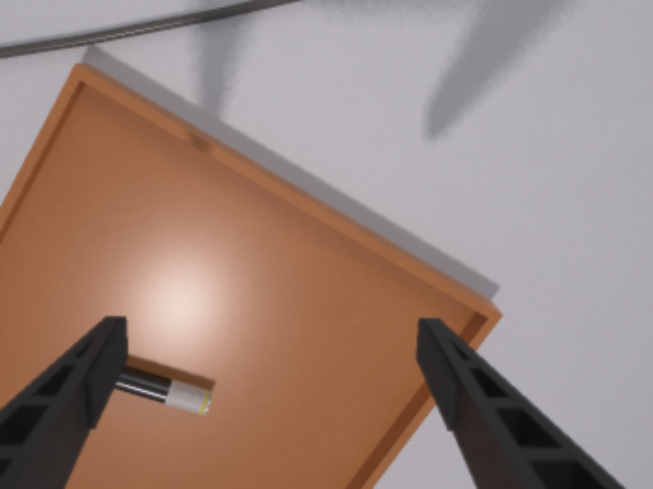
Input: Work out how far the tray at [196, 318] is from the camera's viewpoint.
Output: About 9.7 inches.
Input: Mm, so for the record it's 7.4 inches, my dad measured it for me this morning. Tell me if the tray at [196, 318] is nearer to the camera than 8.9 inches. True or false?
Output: True.
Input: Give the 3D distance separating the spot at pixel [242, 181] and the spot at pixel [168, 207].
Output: About 1 inch.
